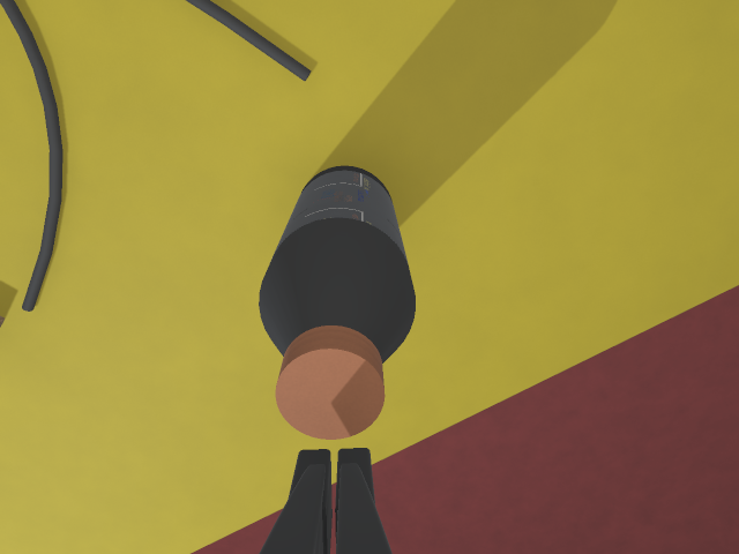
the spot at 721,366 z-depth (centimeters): 126.2
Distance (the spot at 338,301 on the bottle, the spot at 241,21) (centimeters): 18.8
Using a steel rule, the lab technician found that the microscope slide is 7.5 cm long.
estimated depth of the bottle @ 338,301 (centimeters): 15.7
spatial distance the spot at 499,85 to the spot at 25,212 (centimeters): 28.7
